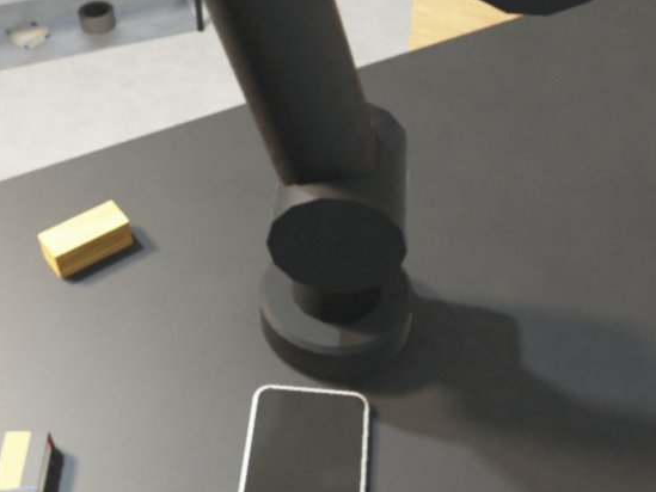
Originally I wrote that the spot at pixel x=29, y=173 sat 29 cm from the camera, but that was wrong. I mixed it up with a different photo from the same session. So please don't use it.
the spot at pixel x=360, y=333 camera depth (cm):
57
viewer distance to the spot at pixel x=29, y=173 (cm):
72
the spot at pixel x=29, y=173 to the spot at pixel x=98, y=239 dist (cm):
13
